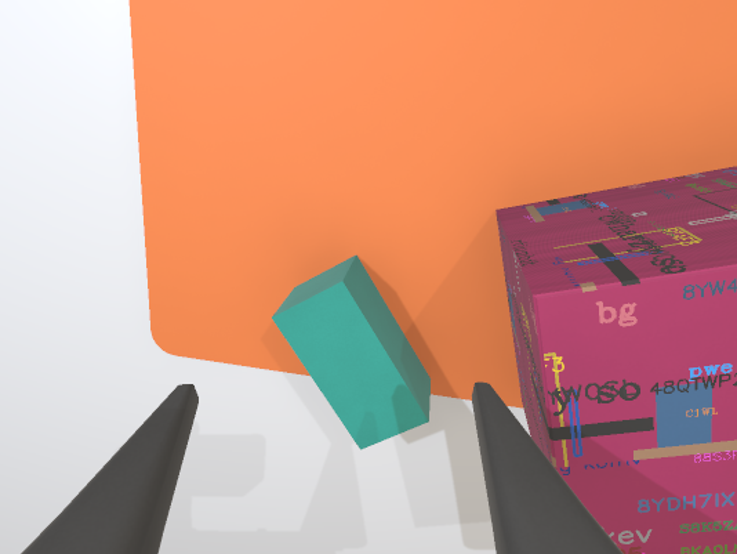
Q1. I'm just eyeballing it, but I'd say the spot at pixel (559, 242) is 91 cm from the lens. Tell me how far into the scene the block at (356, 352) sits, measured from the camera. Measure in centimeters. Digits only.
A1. 20.1

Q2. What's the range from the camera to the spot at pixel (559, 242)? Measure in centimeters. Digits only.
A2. 15.2

